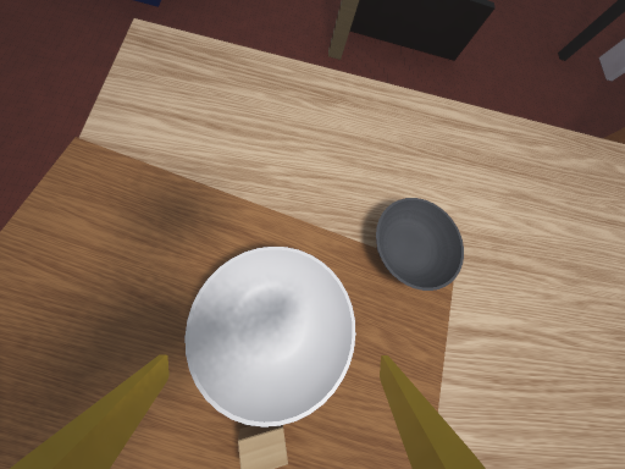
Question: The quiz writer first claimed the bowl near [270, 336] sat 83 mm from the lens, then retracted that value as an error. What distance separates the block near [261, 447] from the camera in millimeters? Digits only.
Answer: 199

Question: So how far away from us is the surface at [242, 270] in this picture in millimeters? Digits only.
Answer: 238

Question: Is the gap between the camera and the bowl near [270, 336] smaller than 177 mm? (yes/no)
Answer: no

